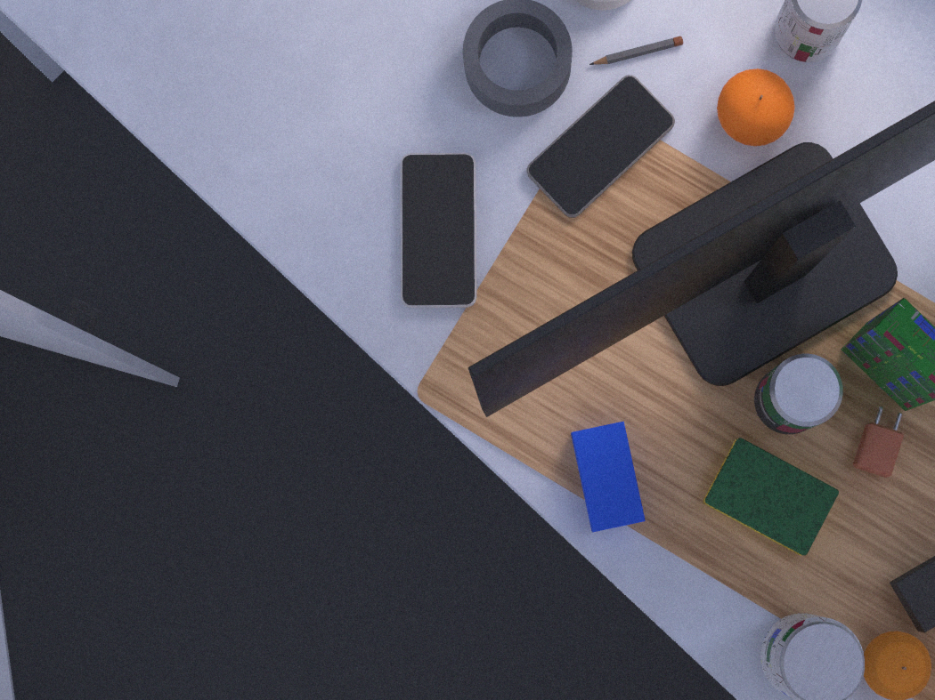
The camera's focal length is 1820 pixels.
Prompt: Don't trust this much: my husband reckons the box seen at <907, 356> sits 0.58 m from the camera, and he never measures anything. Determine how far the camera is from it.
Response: 1.58 m.

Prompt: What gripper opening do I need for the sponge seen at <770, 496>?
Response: 0.07 m.

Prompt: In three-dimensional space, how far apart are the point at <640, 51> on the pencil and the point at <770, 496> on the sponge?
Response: 0.45 m.

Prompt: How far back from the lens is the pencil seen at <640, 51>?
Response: 1.78 m.

